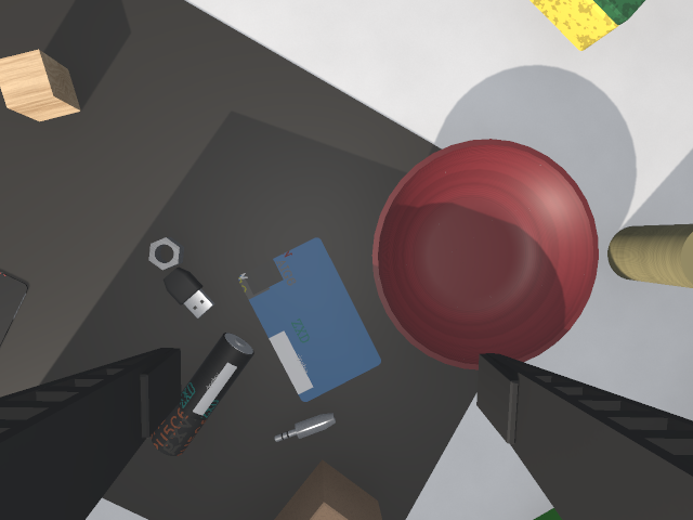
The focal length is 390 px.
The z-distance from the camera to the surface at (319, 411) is 0.24 metres.
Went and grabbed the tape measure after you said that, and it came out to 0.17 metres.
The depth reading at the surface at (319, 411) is 0.17 metres.
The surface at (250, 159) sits 0.16 metres from the camera.
